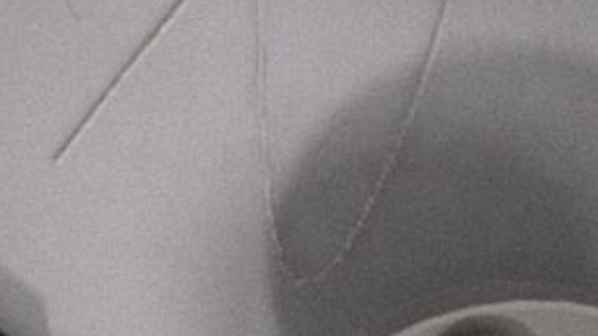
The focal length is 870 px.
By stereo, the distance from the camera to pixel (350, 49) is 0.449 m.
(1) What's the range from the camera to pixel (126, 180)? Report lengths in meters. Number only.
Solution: 0.47
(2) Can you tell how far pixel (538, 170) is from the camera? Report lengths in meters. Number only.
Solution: 0.469
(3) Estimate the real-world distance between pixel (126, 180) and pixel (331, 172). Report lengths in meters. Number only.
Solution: 0.112
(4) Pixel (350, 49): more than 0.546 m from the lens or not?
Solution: No
